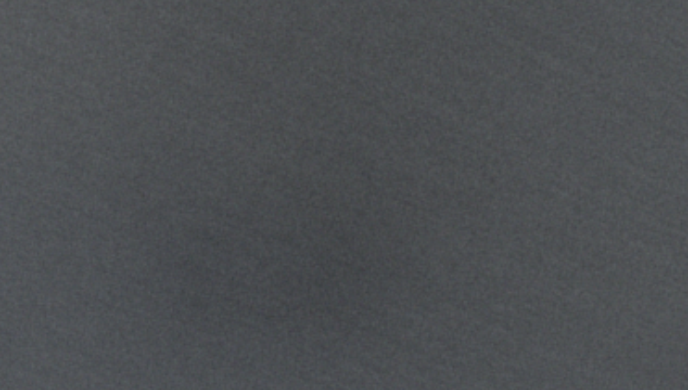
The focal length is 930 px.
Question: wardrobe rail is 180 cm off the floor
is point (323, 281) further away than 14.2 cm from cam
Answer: Yes.

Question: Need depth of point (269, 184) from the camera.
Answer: Approximately 16.4 cm.

